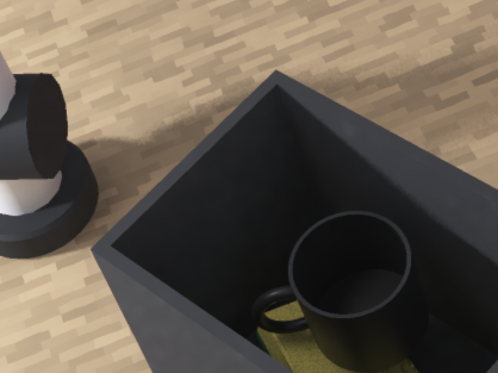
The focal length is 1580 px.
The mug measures 0.11 metres across.
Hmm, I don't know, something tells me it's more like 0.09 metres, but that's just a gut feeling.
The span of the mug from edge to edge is 0.11 metres.
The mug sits 1.22 metres from the camera.
